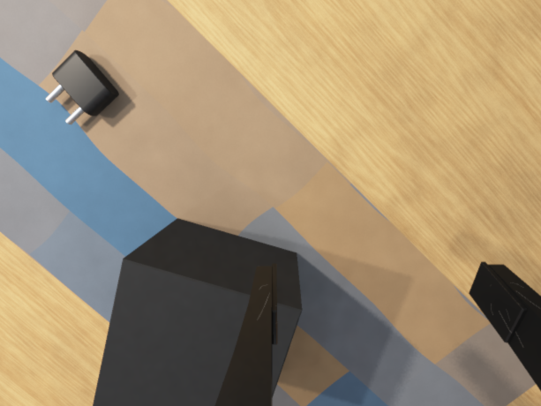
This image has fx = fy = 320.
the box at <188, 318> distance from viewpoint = 0.163 metres.
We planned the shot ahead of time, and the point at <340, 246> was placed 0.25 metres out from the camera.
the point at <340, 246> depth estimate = 0.25 metres.
